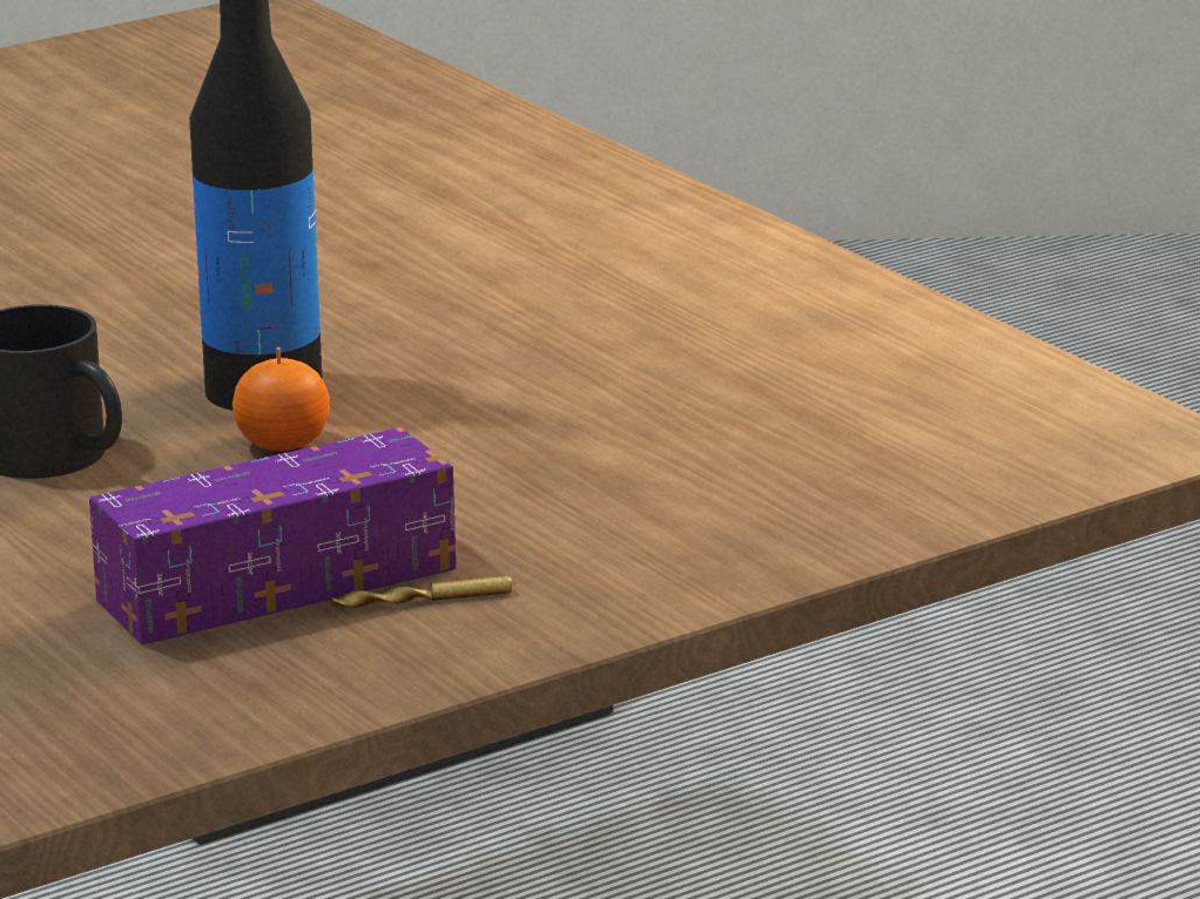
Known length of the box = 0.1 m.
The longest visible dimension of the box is 0.1 m.
